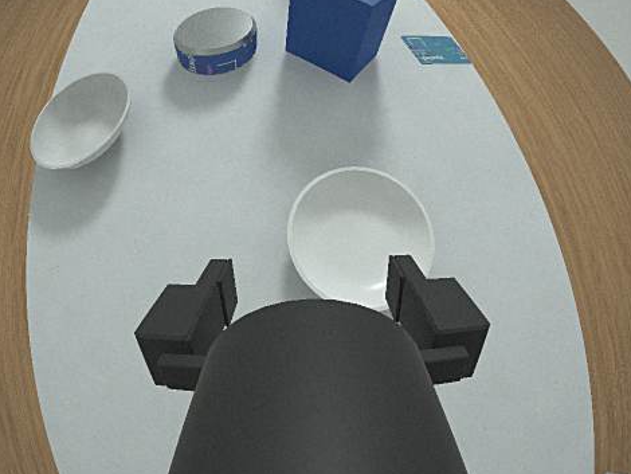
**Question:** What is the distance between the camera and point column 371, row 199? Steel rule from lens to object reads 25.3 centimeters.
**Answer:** 25.3 centimeters

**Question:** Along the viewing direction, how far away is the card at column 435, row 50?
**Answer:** 33.9 centimeters

